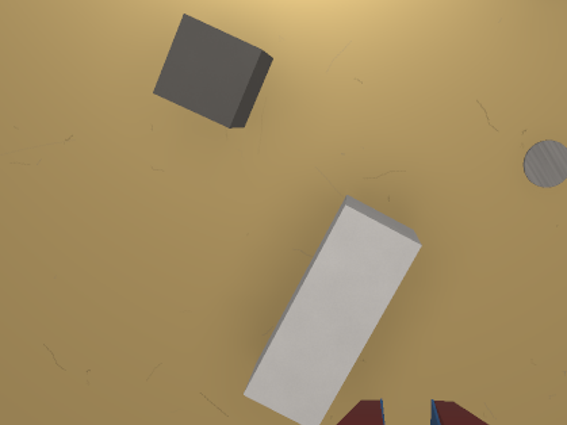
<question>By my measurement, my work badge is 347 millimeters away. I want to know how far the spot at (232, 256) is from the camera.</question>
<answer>320 millimeters</answer>
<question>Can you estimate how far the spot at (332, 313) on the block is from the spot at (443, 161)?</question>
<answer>95 millimeters</answer>
